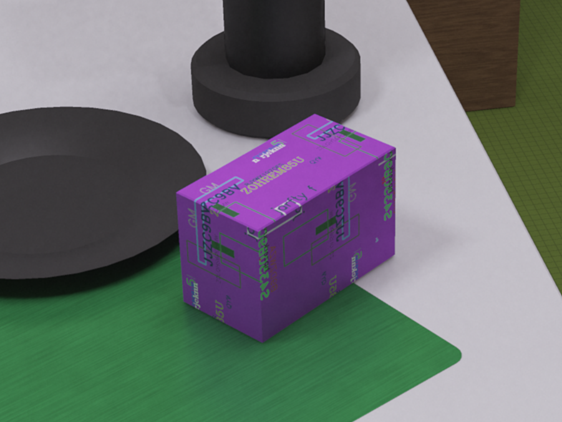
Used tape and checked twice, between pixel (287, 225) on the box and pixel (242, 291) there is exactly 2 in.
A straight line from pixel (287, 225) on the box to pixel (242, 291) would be 2 in long.
